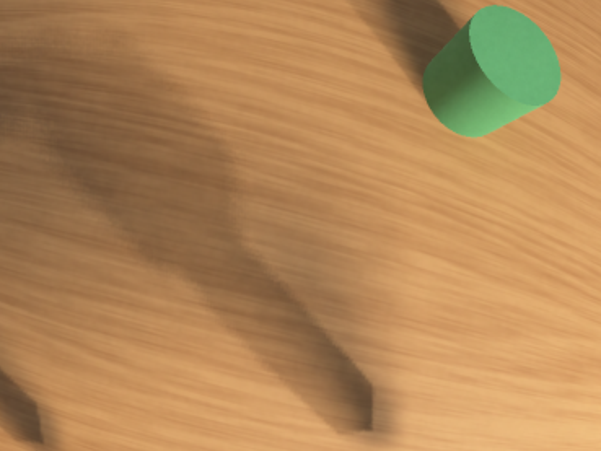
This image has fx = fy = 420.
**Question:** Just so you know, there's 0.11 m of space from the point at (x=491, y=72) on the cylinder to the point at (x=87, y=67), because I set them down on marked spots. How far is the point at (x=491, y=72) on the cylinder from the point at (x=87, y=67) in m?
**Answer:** It comes to 0.11 m.

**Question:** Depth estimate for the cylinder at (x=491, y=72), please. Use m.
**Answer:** It's 0.092 m away.

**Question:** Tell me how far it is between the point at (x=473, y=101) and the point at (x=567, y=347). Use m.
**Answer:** I get 0.088 m.

